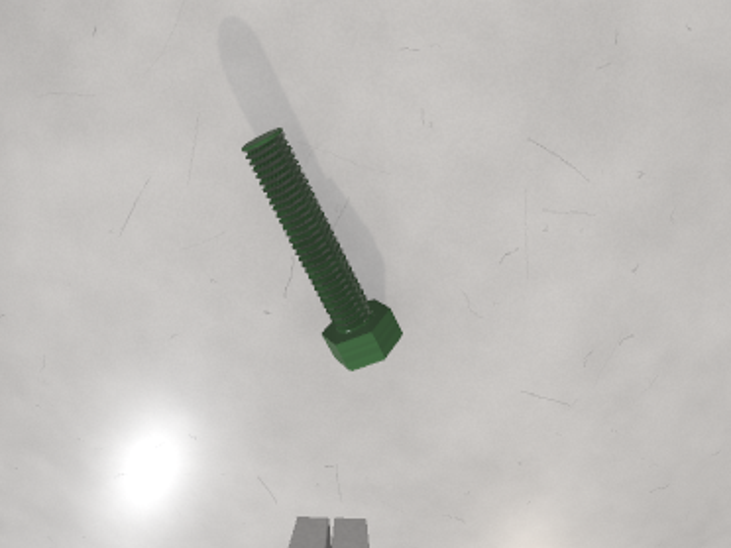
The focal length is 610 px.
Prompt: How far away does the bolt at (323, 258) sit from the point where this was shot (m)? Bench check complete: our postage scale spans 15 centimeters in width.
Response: 0.158

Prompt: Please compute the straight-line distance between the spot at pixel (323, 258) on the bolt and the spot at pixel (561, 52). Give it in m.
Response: 0.082

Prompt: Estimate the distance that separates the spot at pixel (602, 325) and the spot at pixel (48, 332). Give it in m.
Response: 0.183

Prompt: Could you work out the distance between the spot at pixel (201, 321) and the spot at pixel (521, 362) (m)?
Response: 0.101

